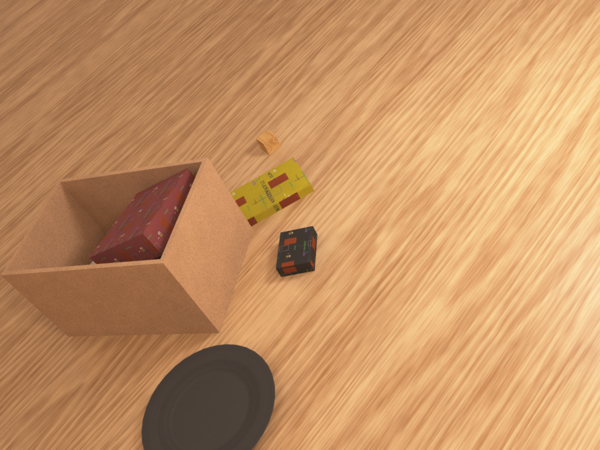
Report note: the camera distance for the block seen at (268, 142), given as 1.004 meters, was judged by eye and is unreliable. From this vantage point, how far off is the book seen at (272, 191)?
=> 1.471 meters
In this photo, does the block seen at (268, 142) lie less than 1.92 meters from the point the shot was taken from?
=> yep
